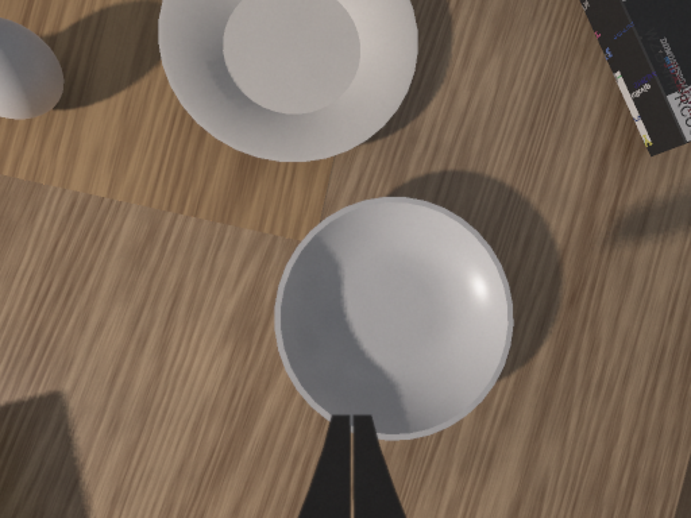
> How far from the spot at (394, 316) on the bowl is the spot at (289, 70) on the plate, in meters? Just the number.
0.153
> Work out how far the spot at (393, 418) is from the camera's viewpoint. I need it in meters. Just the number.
0.202
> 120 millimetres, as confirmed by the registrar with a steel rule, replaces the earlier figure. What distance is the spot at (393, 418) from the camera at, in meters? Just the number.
0.12
